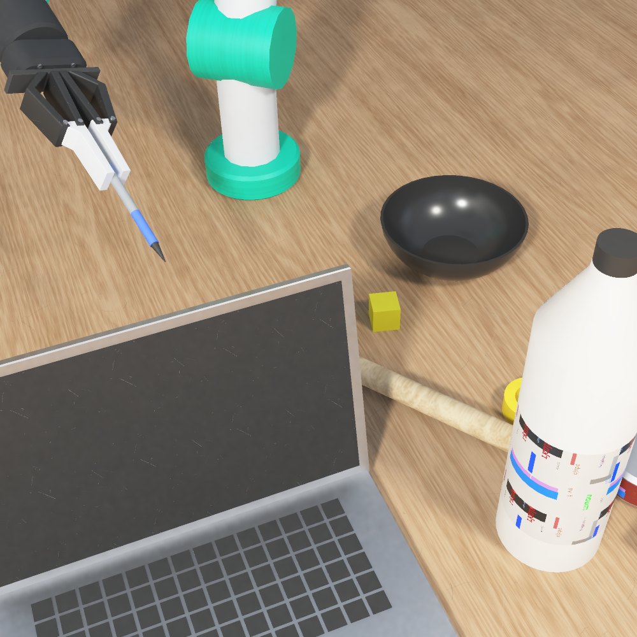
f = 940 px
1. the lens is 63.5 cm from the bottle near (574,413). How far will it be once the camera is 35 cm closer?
That would be 28.5 cm.
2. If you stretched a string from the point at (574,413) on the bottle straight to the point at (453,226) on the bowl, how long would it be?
Straight line: 48.2 cm.
